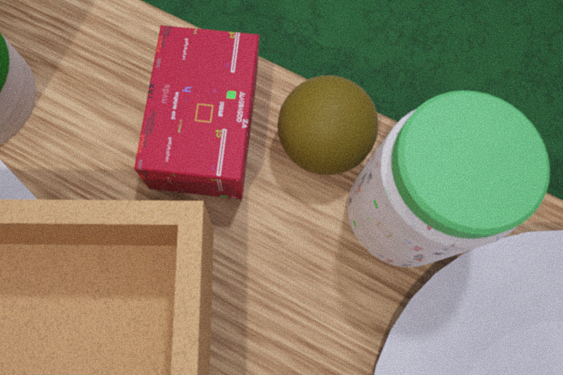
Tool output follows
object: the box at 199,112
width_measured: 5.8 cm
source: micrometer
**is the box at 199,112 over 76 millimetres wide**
Nope

